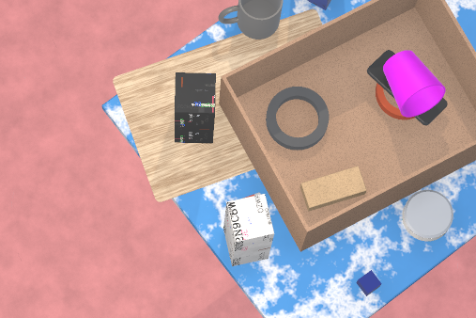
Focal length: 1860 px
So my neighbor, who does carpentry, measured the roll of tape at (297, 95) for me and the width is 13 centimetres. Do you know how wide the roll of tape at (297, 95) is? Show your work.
True span = 13.0 cm, as given
Answer: 13.0 cm
